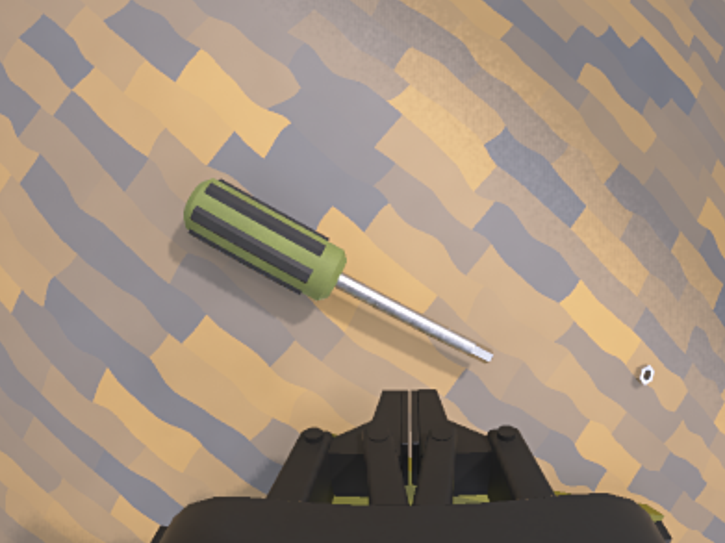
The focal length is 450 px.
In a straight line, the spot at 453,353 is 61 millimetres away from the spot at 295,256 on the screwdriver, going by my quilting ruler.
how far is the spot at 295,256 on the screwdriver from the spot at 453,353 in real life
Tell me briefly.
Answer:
Straight line: 61 millimetres.
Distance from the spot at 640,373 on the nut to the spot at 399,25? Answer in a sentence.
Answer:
I get 160 millimetres.
